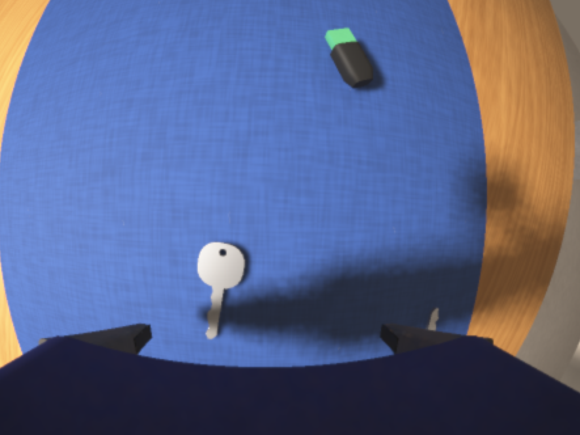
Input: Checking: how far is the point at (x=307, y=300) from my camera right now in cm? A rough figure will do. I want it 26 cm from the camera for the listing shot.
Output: roughly 13 cm
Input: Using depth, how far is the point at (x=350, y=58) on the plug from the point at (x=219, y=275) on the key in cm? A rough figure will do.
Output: roughly 13 cm
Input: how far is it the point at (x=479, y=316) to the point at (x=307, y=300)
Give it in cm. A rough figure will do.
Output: roughly 15 cm
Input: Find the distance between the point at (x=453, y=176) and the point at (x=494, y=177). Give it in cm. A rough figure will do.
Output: roughly 5 cm
